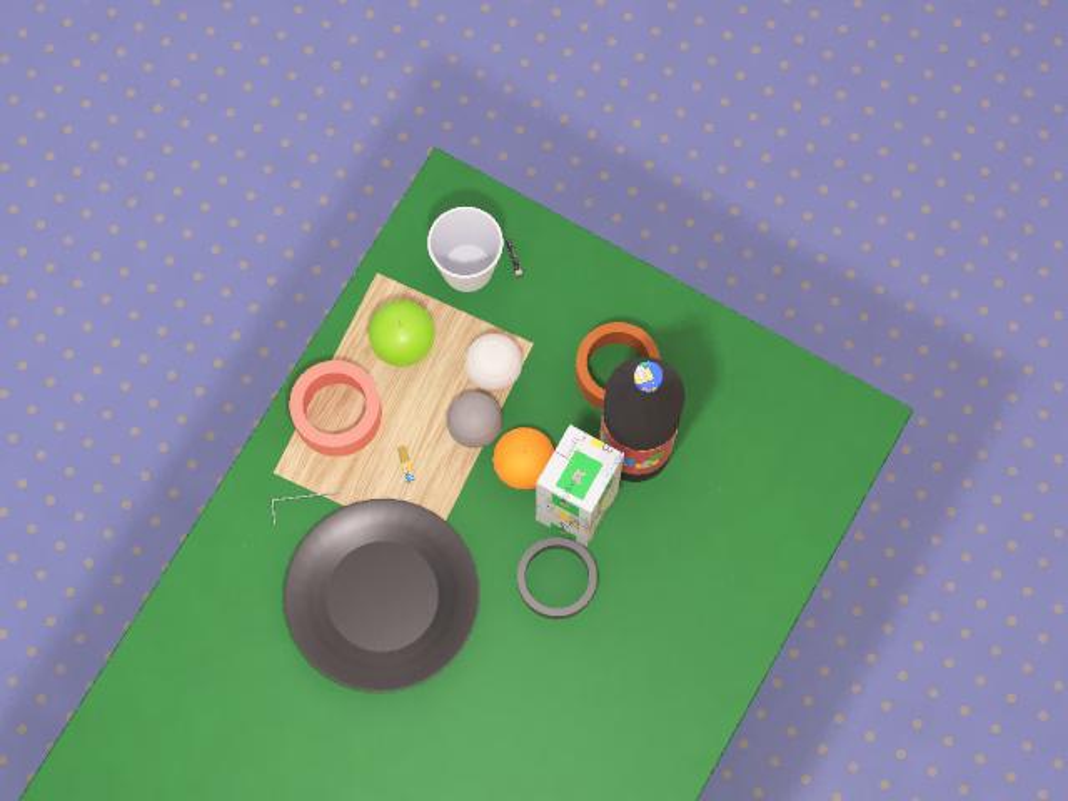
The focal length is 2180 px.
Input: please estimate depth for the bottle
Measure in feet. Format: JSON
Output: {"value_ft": 7.7}
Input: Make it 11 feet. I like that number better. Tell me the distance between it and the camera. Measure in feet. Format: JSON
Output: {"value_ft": 7.7}
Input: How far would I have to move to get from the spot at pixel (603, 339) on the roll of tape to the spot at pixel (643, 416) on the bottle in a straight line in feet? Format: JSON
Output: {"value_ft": 0.9}
